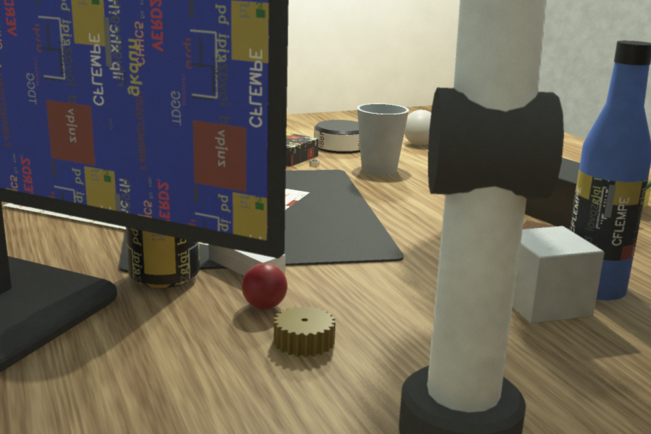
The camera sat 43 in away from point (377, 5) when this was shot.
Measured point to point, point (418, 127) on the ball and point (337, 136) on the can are 4.1 in apart.
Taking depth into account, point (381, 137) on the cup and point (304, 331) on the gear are 15.1 in apart.
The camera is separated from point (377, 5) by 43 in.
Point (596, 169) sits 20.6 in from the camera.
